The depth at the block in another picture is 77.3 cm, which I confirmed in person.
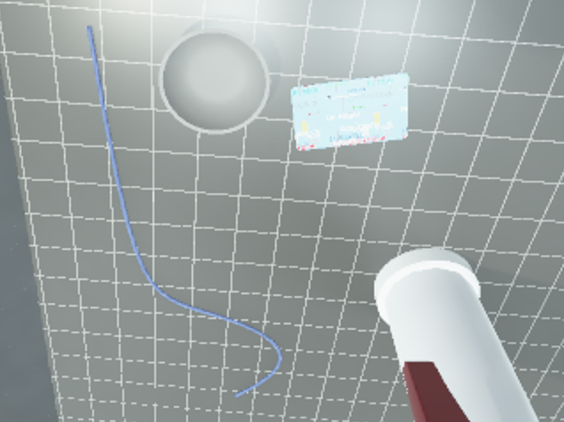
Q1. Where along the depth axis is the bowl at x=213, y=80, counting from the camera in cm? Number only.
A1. 39

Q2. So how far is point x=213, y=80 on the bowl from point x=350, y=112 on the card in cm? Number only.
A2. 10.7

